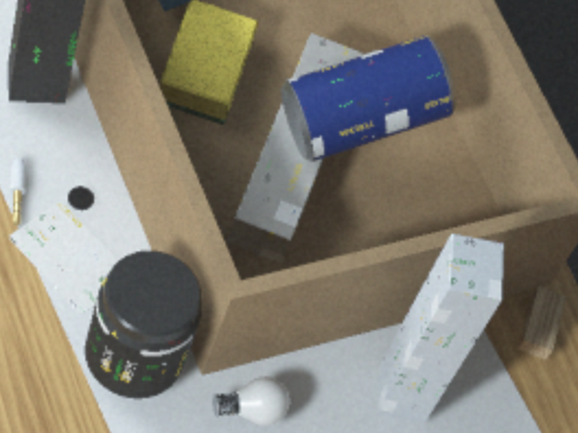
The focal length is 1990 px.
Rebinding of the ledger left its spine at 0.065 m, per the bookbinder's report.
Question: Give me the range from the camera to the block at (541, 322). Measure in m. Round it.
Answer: 1.6 m.

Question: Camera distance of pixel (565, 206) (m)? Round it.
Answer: 1.5 m.

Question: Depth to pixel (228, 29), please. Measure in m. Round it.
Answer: 1.6 m.

